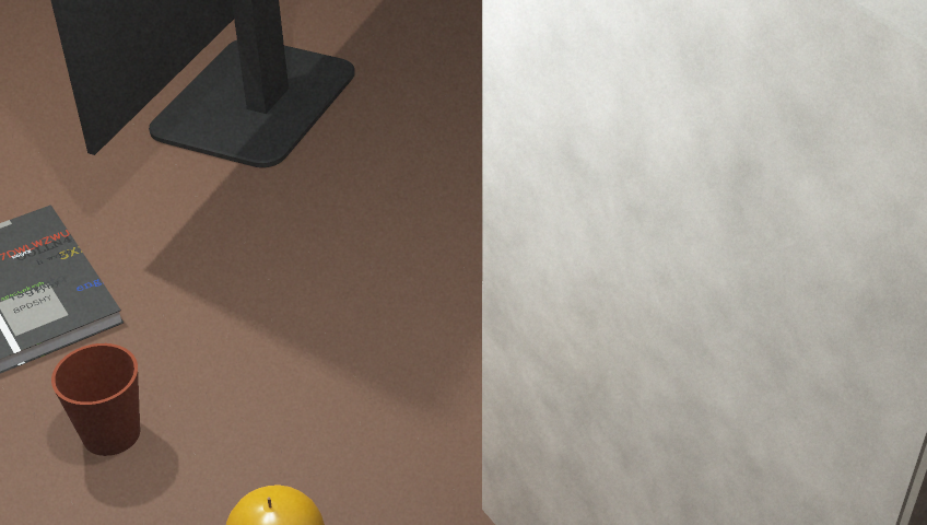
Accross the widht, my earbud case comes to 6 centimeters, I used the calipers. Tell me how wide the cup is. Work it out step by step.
Depth: about 112.0 cm
Edges: (60, 401), (137, 398)
Size in the image = sqrt((137 - 60)^2 + (401 - 398)^2) = 77 px
Focal length: about 1340 px
Actual size = depth * size in the image / focal length = 112.0 * 77 / 1340 = 6.4 cm
